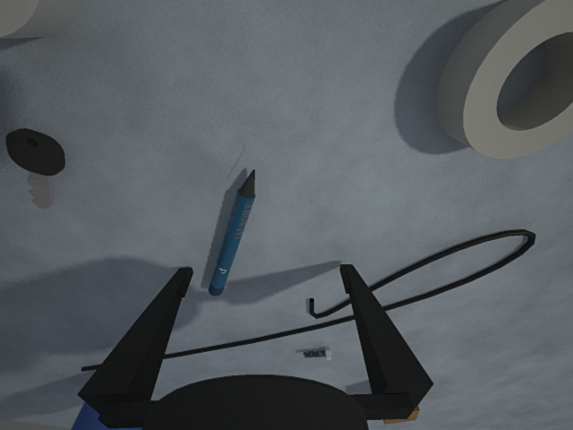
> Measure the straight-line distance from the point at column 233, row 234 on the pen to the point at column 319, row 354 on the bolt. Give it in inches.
About 6.4 inches
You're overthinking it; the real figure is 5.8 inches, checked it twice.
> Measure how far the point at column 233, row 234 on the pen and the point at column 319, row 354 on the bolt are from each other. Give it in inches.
5.8 inches
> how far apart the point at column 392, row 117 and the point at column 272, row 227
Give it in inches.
About 3 inches
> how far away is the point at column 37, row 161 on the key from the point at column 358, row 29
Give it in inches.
About 5.2 inches
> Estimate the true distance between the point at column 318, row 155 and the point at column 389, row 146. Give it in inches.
About 1.2 inches
